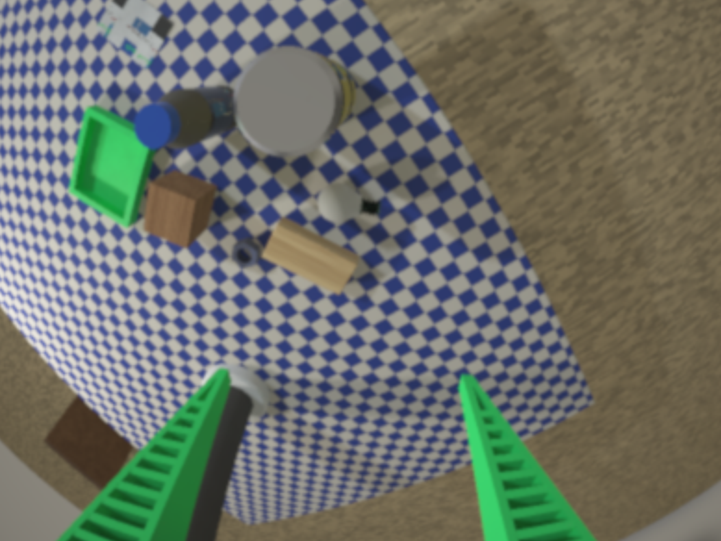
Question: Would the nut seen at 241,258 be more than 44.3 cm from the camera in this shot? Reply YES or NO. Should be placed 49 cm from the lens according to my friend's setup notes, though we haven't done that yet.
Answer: NO

